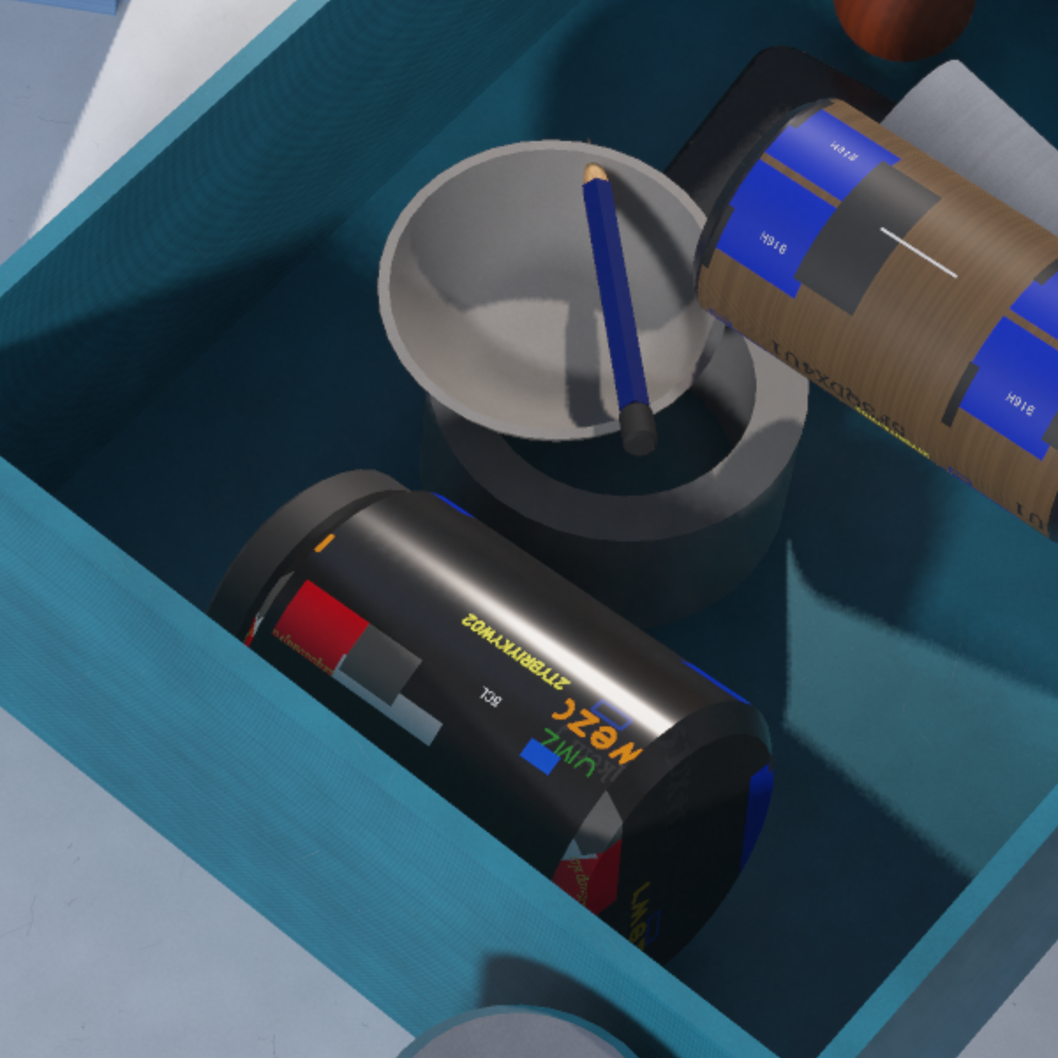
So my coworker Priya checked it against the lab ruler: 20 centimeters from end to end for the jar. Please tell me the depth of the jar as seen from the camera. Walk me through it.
True span = 20.0 cm (given)
Edge pixels: (280, 507), (744, 864)
Apparent span = sqrt((744 - 280)**2 + (864 - 507)**2) = 585 px
Focal length ~ 4310 px
Depth = focal length * true span / apparent span = 4310 * 20.0 / 585 = 147.4 cm
